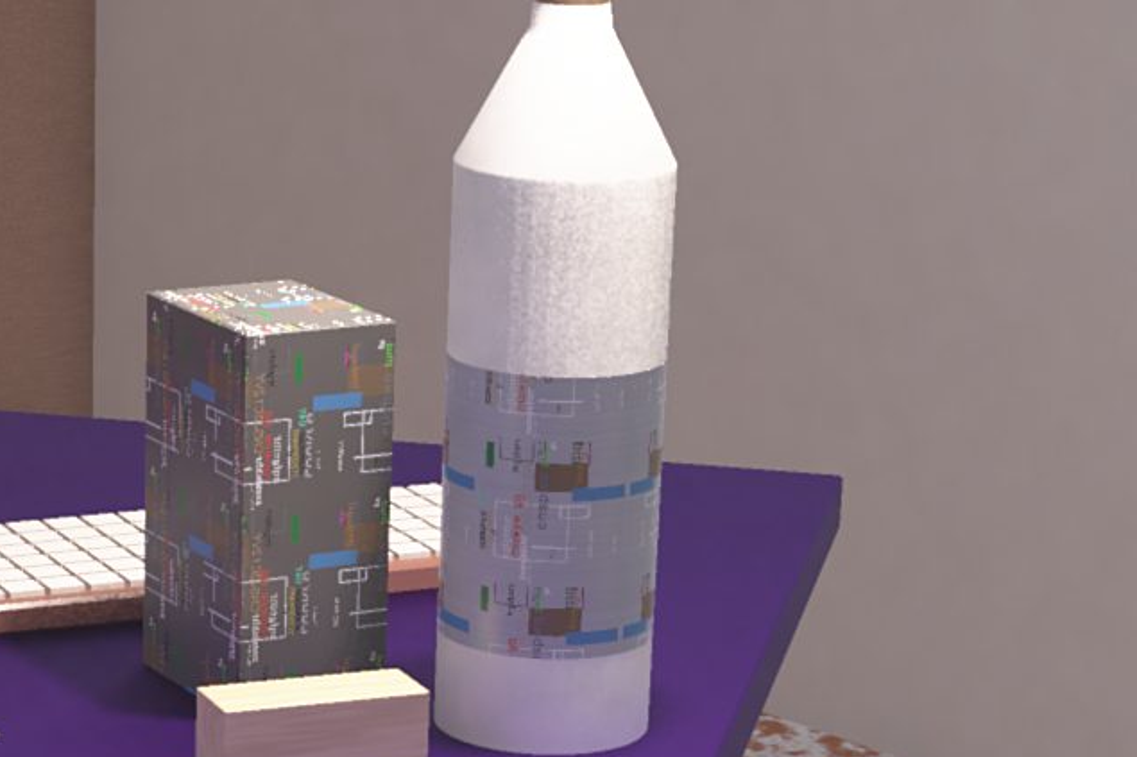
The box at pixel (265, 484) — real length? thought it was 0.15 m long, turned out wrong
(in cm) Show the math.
Distance from the camera: about 159.3 cm
Endpoints: (267, 681), (271, 282)
Apparent span = sqrt((271 - 267)^2 + (681 - 282)^2) = 399 px
Focal length: about 3850 px
True span = distance from the camera * apparent span / focal length = 159.3 * 399 / 3850 = 16.5 cm
